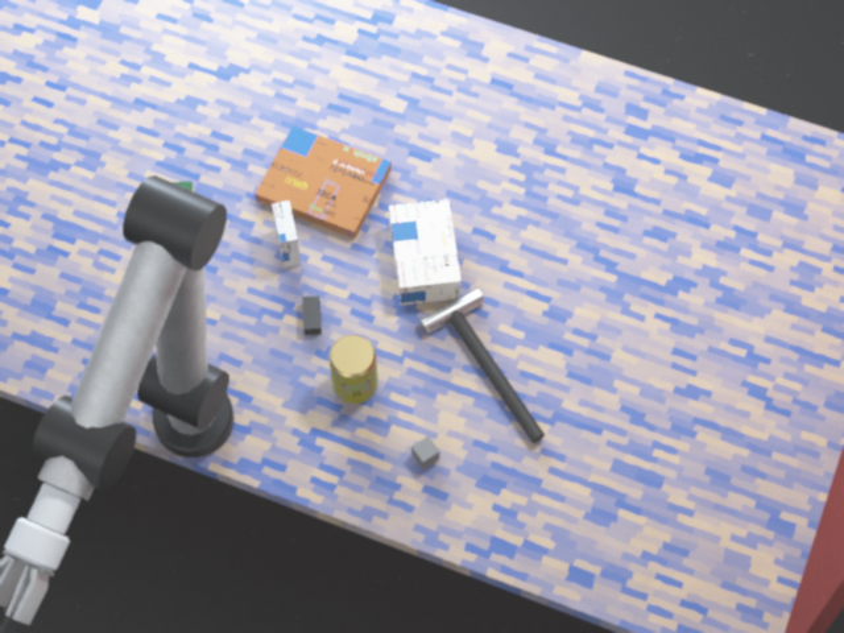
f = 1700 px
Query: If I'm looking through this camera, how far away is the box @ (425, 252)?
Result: 2.8 metres from the camera.
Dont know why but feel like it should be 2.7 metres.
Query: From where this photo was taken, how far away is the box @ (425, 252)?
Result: Around 2.8 metres.
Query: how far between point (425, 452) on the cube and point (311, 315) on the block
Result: Close to 0.31 metres.
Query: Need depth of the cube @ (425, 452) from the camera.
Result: The depth is 2.67 metres.
